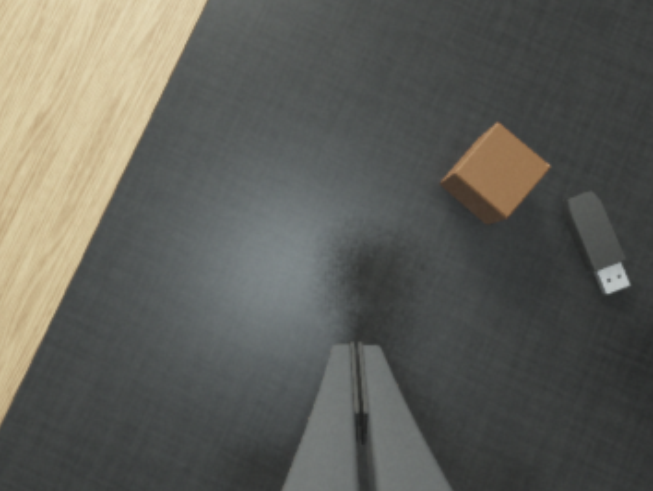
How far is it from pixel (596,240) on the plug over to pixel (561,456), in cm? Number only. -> 10.3
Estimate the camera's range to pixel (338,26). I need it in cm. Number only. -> 27
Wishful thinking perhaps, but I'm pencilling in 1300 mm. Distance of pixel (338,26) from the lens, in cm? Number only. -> 27
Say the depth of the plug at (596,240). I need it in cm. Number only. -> 25.6
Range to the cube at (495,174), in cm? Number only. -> 23.6
